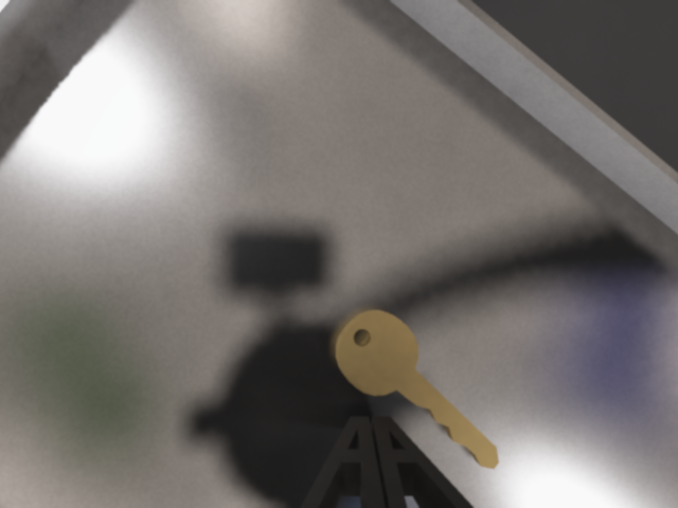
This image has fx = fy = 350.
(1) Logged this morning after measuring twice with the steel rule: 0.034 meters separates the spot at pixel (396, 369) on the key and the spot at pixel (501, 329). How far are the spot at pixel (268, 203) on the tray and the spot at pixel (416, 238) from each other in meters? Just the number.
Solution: 0.042
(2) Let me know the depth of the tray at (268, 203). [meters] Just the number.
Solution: 0.093
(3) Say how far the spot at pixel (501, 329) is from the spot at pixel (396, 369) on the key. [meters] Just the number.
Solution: 0.034
